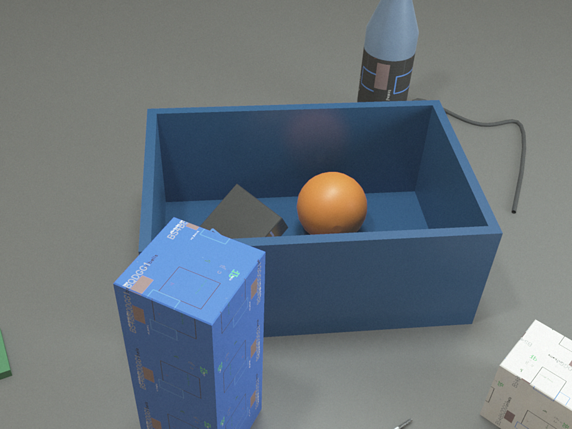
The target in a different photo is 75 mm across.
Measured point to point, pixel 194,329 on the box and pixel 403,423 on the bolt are 241 mm apart.
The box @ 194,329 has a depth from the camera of 433 mm.
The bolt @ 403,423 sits 587 mm from the camera.
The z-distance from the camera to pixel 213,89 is 955 mm.
